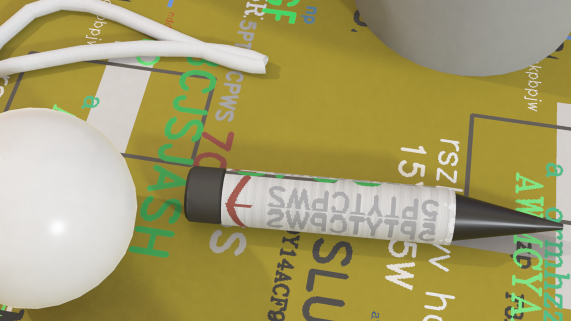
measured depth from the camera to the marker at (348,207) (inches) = 10
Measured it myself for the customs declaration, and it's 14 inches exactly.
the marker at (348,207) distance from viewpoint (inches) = 14
